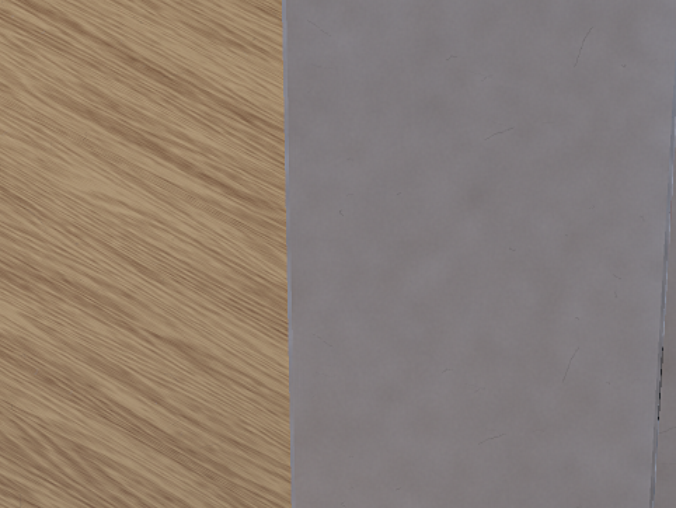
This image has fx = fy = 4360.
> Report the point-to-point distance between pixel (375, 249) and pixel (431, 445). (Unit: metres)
0.13 m
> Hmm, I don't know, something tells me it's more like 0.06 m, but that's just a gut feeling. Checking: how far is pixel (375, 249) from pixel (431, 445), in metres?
0.13 m
